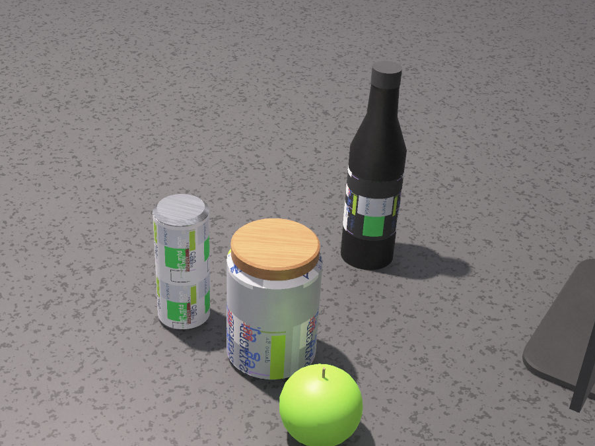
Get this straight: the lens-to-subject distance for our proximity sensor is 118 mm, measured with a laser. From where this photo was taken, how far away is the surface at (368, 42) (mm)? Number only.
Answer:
1563
